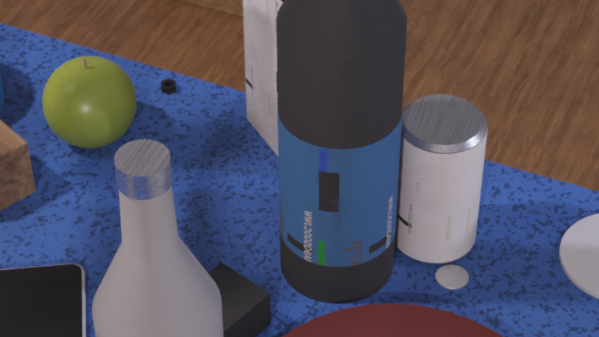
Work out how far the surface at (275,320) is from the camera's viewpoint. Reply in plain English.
The camera is 111 centimeters from the surface at (275,320).
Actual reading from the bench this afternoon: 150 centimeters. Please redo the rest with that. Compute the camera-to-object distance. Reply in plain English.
150 centimeters, going by the figure you gave.
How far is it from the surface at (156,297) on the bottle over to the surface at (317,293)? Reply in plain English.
Straight line: 41.1 centimeters.
